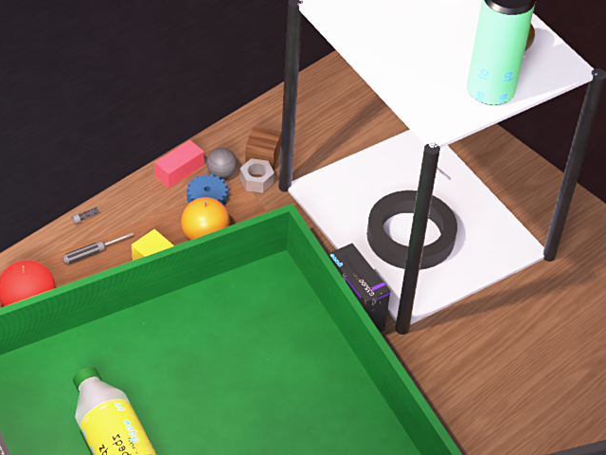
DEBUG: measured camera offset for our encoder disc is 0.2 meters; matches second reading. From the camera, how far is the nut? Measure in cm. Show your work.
Actual size ≈ 4.2 cm
Endpoints: (239, 173), (272, 177)
Size in the image = √((272 - 239)² + (177 - 173)²) = 33 px
Focal length ≈ 1470 px
Depth = focal length × actual size / size in the image = 1470 × 4.2 / 33 = 187.1 cm
